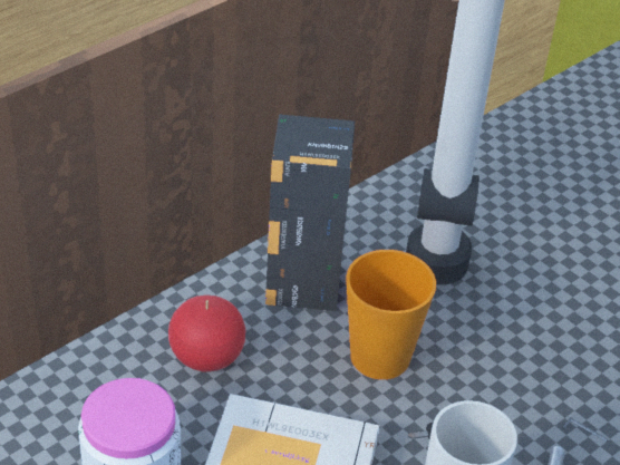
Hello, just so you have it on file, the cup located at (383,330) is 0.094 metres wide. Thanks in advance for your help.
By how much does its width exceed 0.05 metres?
0.044 metres

